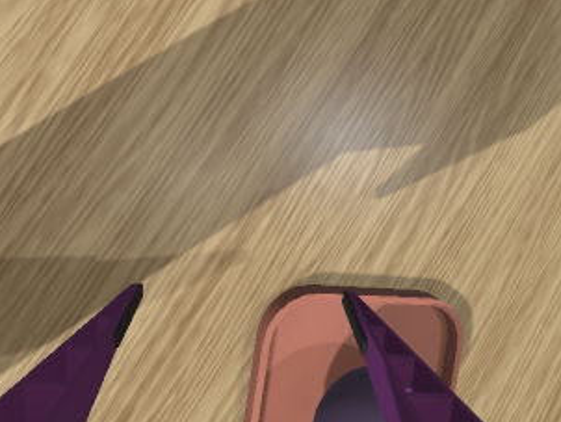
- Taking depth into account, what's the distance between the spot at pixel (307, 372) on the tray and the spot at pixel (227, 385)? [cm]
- 4cm
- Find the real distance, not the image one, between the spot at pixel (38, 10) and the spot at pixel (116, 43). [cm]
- 3.3cm
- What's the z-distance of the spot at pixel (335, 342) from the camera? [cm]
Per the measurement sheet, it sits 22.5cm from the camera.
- 22.5cm
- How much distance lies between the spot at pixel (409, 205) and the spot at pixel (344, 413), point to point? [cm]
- 10.2cm
